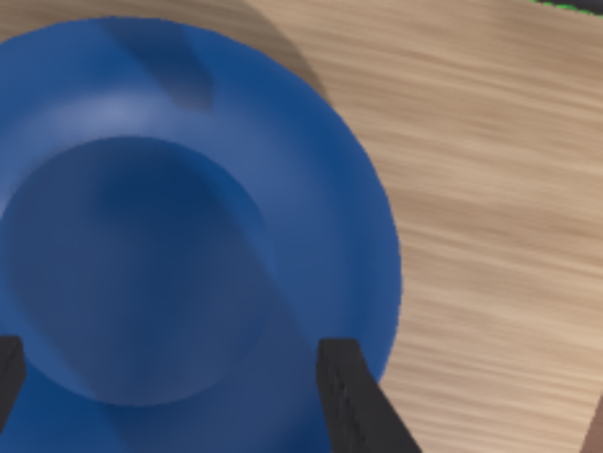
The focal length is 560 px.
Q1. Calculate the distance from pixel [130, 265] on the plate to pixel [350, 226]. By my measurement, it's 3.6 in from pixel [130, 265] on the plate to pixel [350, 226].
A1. 3.6 in

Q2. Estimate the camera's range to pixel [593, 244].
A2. approximately 10.6 in

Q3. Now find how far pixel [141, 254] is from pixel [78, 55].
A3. approximately 3.4 in

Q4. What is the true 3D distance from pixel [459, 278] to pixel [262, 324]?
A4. approximately 3.4 in

